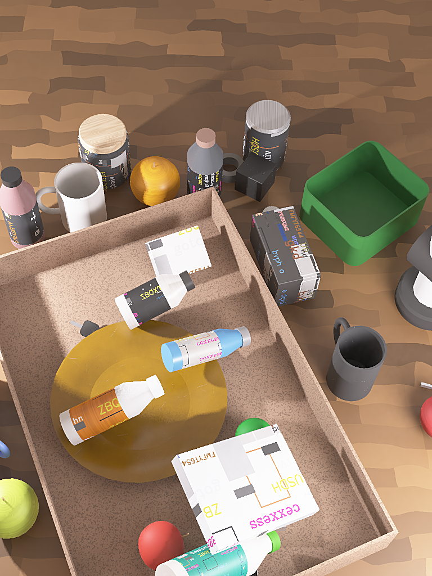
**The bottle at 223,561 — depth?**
103.8 cm

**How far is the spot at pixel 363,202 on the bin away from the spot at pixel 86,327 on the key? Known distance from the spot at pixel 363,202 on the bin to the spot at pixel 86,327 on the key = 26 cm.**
26 cm

